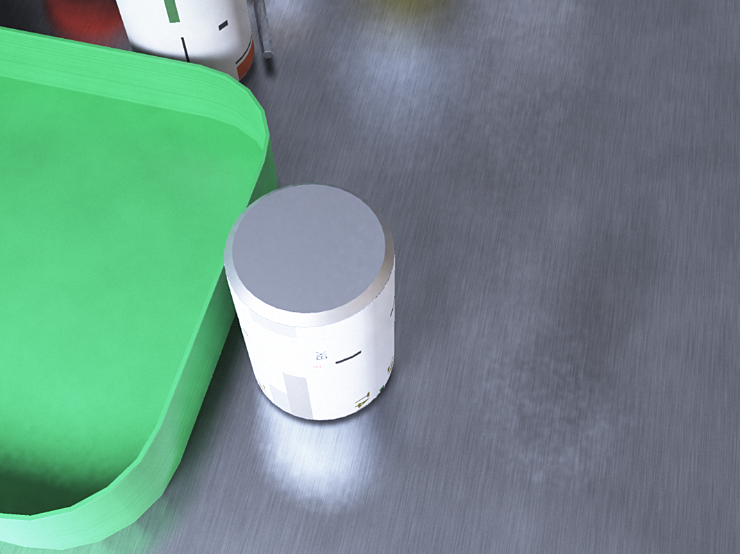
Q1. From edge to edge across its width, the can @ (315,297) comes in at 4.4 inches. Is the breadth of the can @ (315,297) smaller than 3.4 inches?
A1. Nope.

